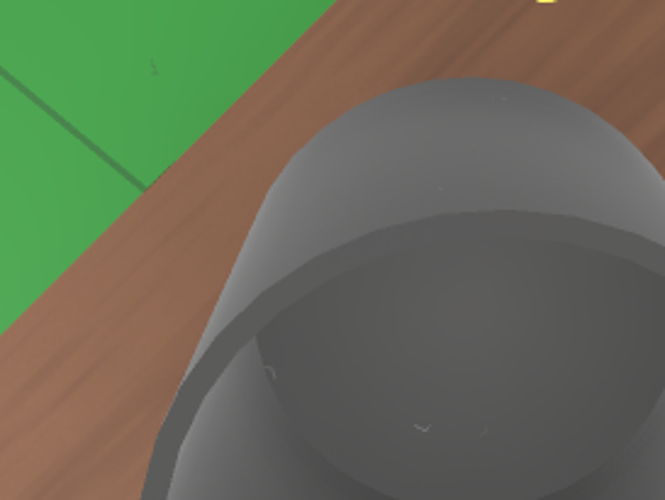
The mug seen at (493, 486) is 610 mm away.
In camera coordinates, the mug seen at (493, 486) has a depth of 610 mm.
